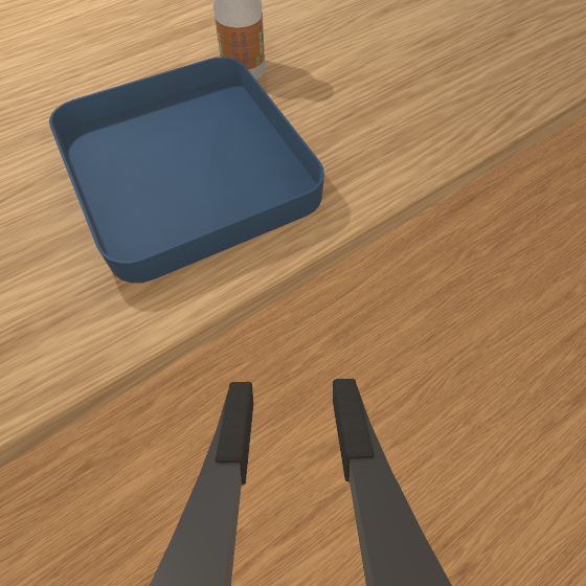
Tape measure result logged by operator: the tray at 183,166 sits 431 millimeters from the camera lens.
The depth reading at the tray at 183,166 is 431 millimeters.
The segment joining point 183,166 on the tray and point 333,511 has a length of 876 millimeters.
